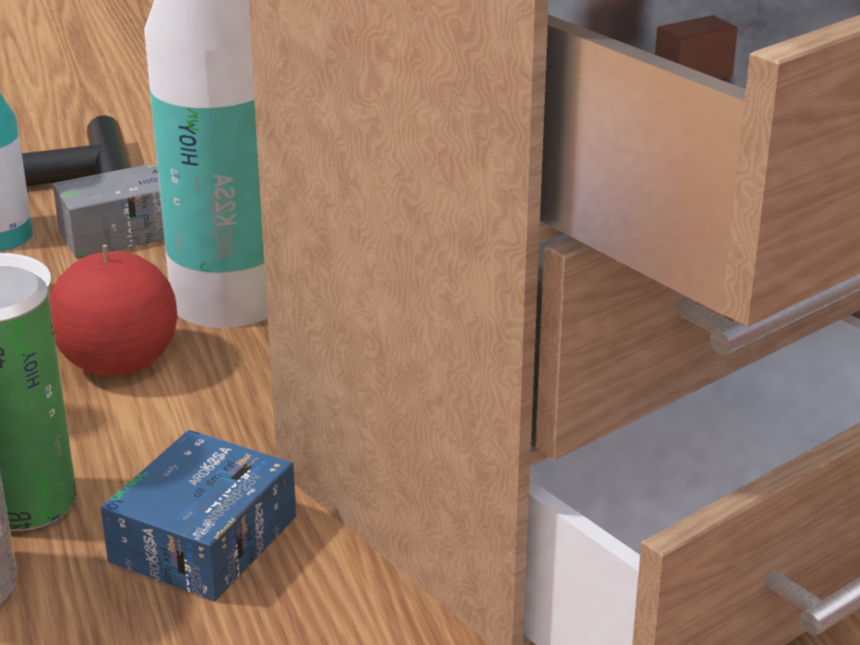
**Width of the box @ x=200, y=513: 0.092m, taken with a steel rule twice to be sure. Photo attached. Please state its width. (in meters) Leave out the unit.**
0.092

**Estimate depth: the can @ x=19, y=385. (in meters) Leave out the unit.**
0.896

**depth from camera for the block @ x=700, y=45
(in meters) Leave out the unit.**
0.837

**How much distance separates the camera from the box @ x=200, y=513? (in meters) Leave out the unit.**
0.894

